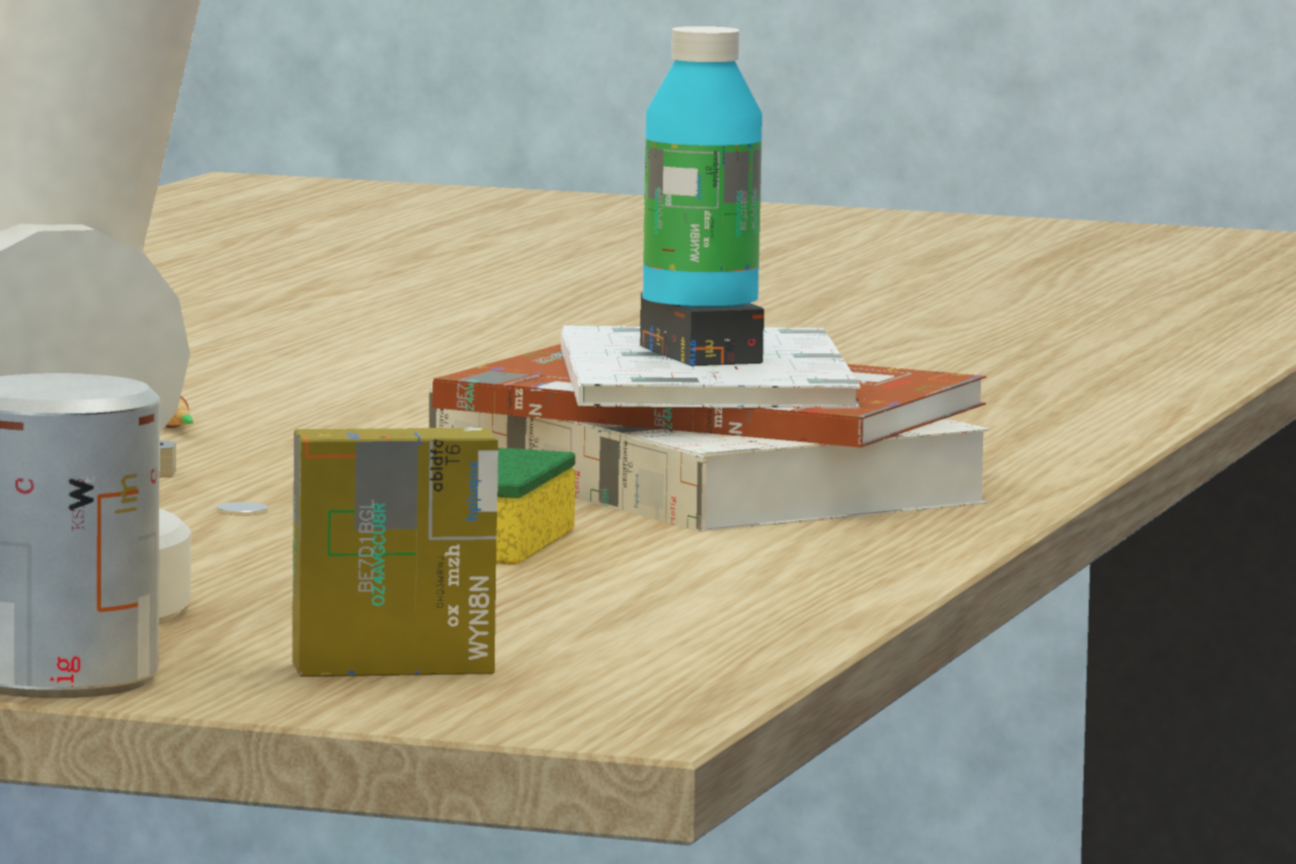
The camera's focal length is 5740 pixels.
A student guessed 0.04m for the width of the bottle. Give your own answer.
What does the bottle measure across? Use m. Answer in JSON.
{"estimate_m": 0.05}
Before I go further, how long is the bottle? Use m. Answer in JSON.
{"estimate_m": 0.12}
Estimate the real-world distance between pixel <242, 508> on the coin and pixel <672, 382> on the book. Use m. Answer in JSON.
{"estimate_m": 0.19}
